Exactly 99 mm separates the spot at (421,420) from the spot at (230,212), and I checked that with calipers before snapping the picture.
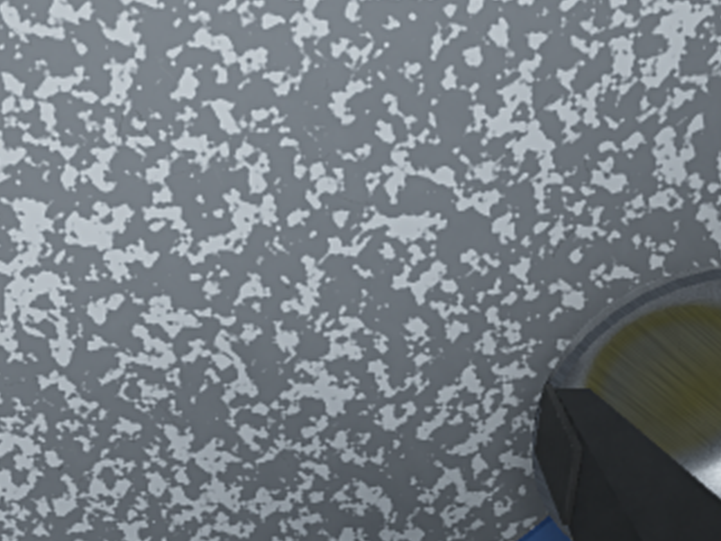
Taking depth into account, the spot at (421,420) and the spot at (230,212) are 99 mm apart.
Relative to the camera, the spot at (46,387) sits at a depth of 290 mm.
